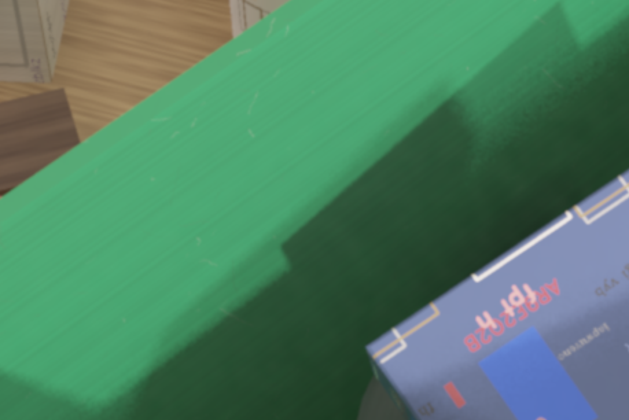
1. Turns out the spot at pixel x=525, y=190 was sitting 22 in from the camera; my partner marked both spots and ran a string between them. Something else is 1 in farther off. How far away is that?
23 in
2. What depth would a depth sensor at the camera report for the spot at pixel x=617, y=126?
22.6 in
